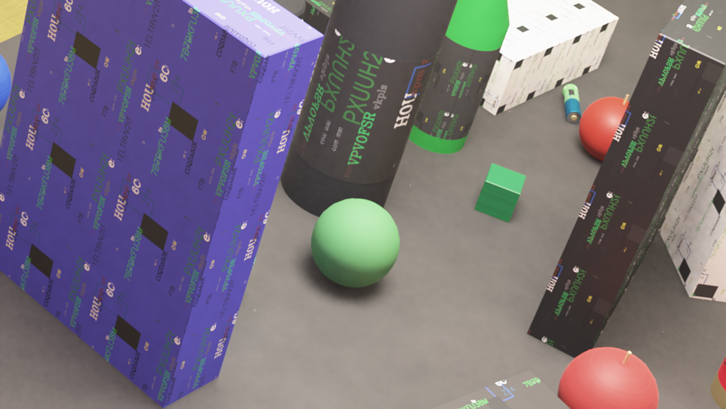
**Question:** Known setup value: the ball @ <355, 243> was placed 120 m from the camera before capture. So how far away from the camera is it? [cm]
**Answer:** About 122 centimetres, going by the photo. Is 120 m a typo?

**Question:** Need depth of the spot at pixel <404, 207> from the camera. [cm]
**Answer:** 137.1 centimetres.

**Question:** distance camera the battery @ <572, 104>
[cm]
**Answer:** 156.3 centimetres.

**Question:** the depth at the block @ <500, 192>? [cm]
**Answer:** 138.2 centimetres.

